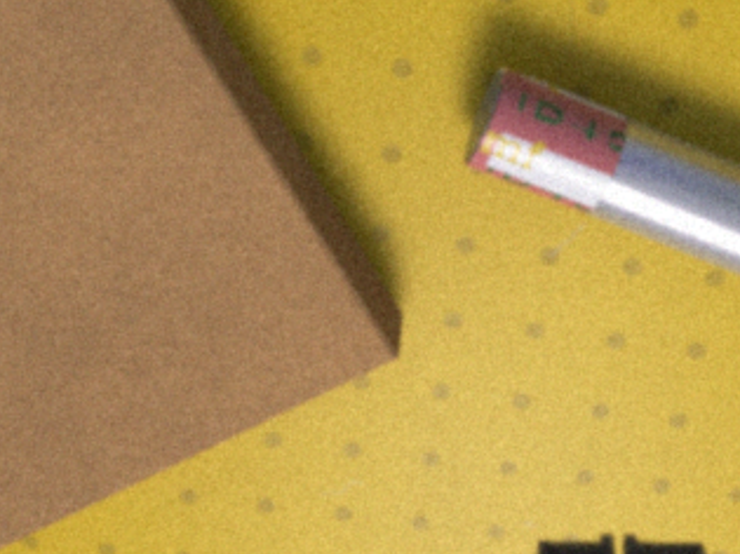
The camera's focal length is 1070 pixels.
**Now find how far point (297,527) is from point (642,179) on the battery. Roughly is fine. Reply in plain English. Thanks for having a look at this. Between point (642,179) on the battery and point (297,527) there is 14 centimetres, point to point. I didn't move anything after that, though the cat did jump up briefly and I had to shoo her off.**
You said it's 14 centimetres.

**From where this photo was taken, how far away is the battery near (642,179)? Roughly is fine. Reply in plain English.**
Depth: 23 centimetres.

